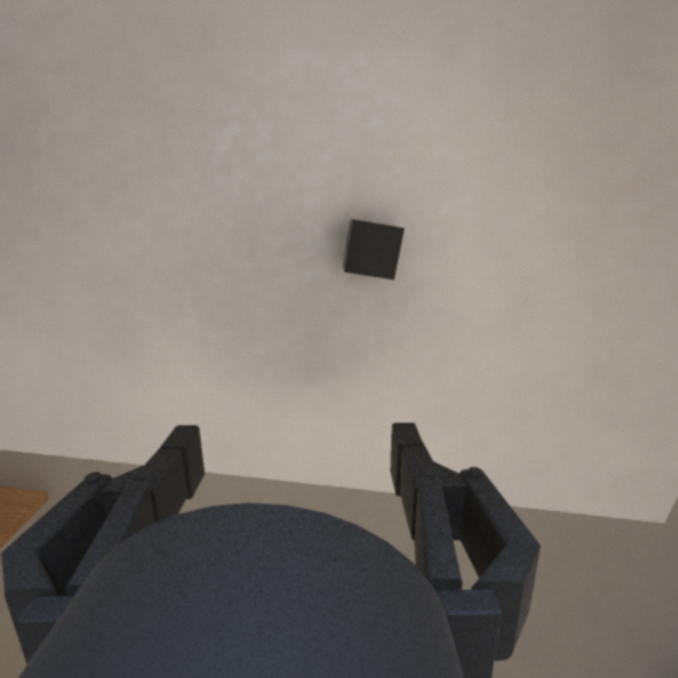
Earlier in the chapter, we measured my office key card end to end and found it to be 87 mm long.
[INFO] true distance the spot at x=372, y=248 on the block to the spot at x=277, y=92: 90 mm
